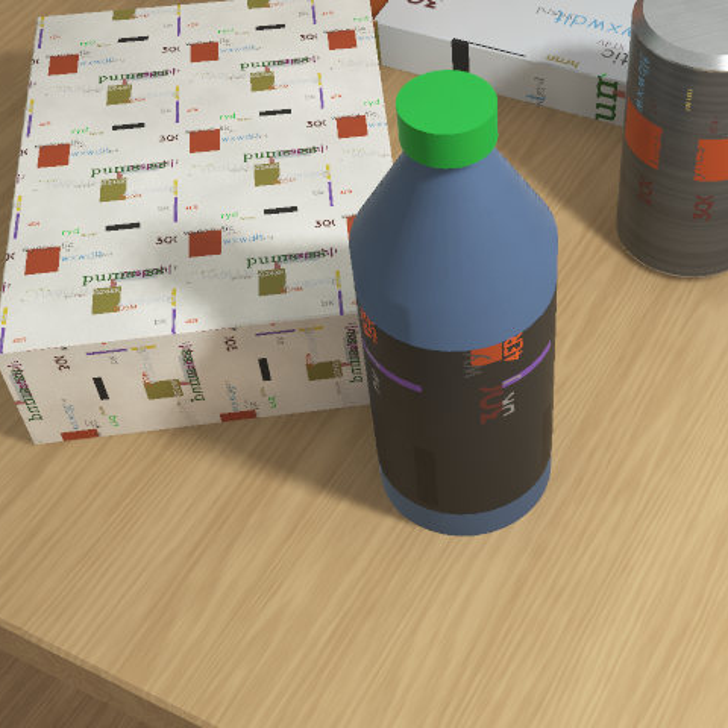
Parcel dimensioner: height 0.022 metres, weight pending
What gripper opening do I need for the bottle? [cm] 6.5 centimeters.
